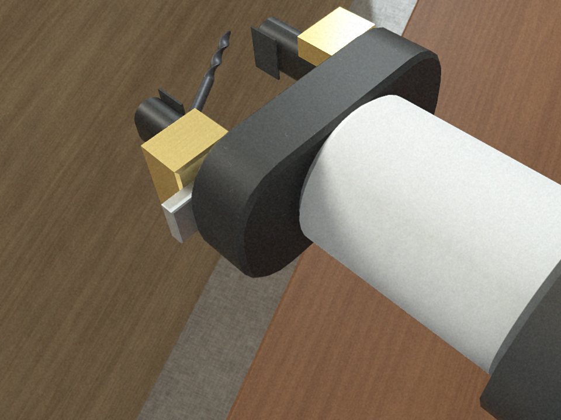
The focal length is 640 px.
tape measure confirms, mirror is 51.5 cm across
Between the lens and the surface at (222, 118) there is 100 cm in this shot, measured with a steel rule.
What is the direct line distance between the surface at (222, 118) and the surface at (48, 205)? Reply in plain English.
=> Straight line: 45.2 cm.
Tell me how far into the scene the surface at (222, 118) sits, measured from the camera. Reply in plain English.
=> It's 100 cm away.
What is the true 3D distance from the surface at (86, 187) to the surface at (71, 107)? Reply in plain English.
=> It comes to 11.1 cm.
